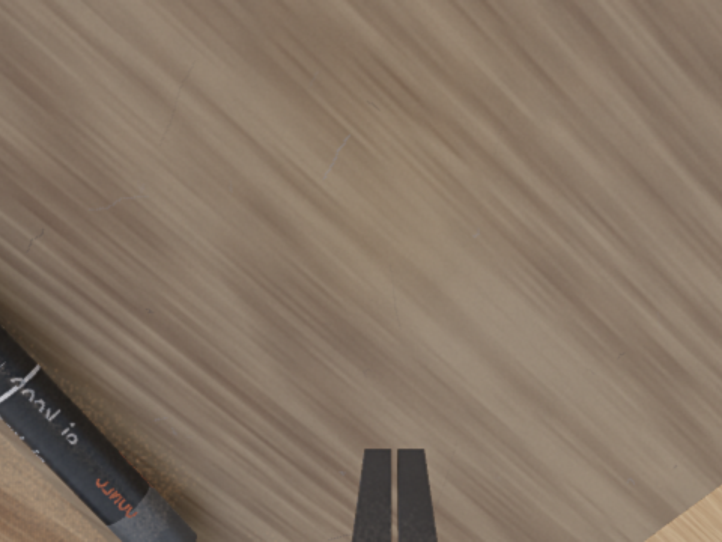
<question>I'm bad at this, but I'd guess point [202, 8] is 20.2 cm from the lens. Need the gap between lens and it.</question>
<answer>around 15.8 cm</answer>
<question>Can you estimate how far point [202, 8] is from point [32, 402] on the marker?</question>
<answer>around 9.9 cm</answer>
